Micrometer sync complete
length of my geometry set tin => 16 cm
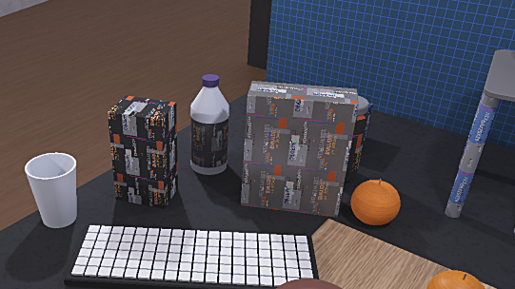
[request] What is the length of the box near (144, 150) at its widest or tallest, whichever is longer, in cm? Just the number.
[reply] 18.2
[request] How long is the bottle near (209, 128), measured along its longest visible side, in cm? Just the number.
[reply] 18.7
